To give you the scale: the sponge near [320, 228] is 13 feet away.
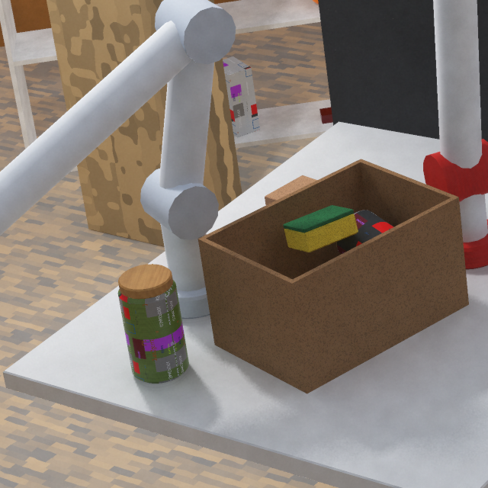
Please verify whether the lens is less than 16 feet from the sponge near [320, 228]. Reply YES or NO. YES.
